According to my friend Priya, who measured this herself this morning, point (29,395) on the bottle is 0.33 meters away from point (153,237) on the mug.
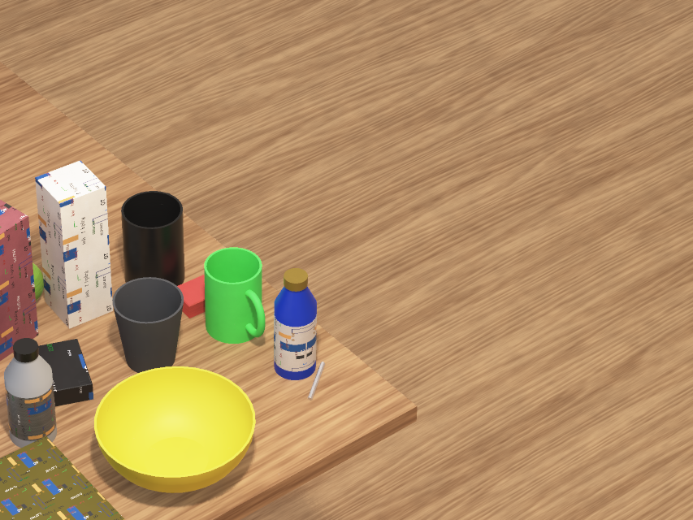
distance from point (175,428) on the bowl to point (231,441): 0.08 meters
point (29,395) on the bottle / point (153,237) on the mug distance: 0.33 meters
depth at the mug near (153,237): 3.07 meters
